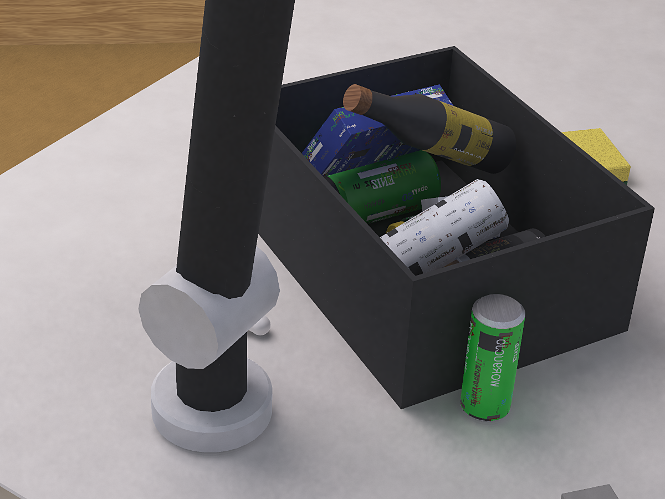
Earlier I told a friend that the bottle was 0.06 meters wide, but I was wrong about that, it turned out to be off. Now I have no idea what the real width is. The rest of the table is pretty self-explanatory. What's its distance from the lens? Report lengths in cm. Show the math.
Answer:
Actual size ~ 5.8 cm
Endpoints: (420, 149), (437, 100)
Apparent size = sqrt((437 - 420)**2 + (149 - 100)**2) = 52 px
Focal length ~ 1340 px
Depth = focal length * actual size / apparent size = 1340 * 5.8 / 52 = 149.5 cm
